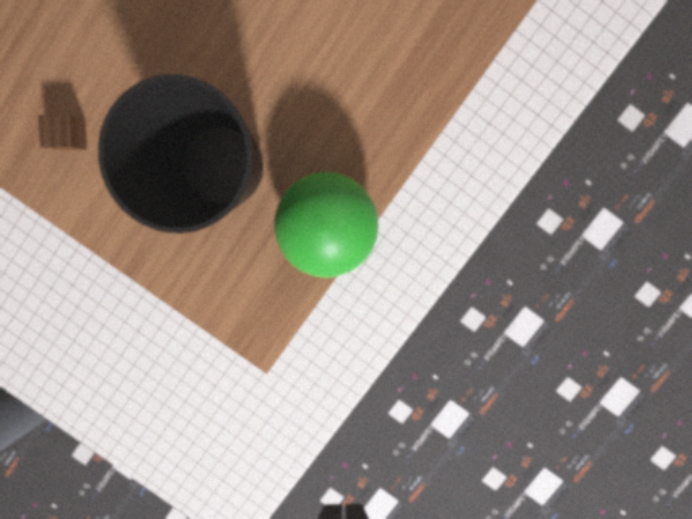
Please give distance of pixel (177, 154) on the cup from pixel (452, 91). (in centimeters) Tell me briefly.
Looks like 19 centimetres.

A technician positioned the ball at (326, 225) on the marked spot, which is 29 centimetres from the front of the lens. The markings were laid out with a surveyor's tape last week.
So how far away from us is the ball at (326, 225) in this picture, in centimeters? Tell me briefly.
That's 29 centimetres.

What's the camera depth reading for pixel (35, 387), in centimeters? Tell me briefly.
The depth is 38 centimetres.

